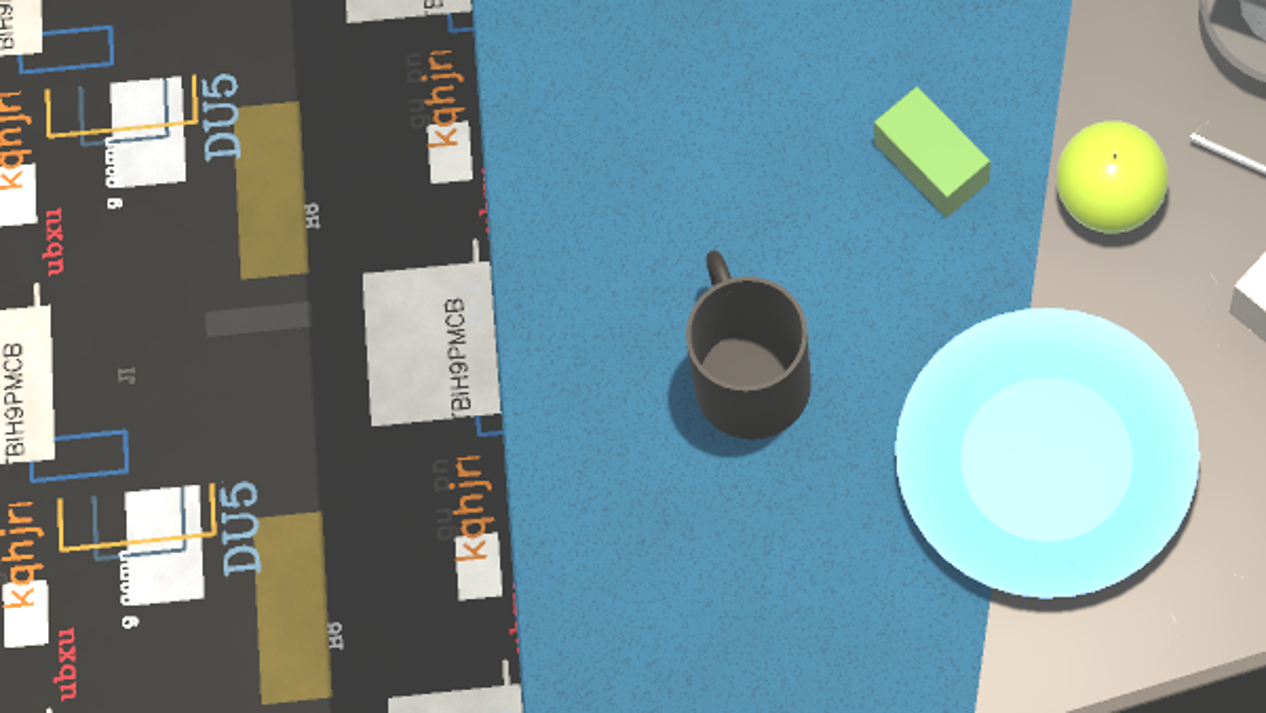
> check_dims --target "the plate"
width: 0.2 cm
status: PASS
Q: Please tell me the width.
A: Roughly 0.2 metres. The 0.2 cm figure must have the wrong number or unit.
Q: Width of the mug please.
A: 0.08 metres.
